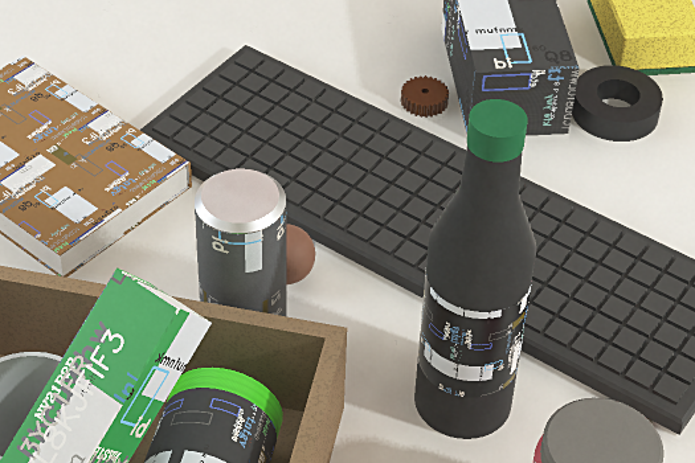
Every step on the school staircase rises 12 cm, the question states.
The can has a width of 5.1 cm.
